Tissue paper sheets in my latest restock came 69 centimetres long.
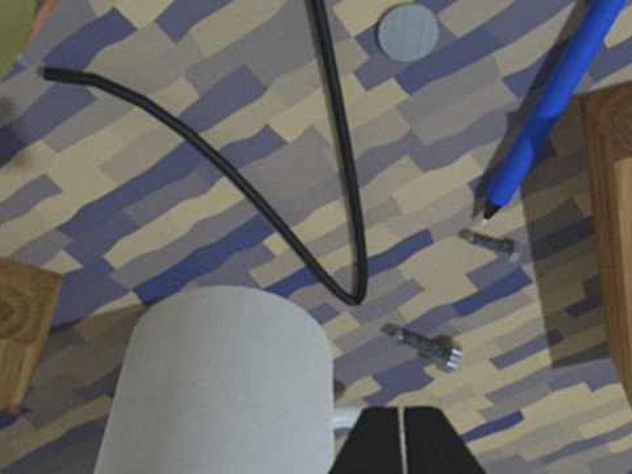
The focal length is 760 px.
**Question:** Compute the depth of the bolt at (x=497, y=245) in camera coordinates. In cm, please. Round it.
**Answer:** 29

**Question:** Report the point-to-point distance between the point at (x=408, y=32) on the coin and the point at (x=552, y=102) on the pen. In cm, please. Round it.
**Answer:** 5

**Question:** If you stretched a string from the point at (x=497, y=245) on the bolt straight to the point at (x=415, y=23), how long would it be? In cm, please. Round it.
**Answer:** 10

